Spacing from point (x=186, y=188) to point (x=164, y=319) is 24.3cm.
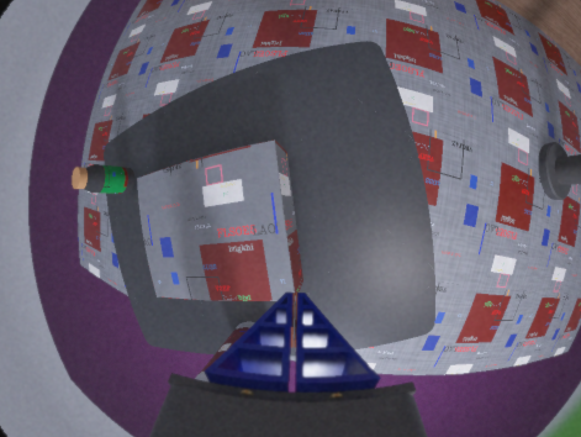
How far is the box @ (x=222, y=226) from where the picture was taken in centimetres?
The depth is 21cm.

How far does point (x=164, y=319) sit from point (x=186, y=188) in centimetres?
I get 24.3cm.

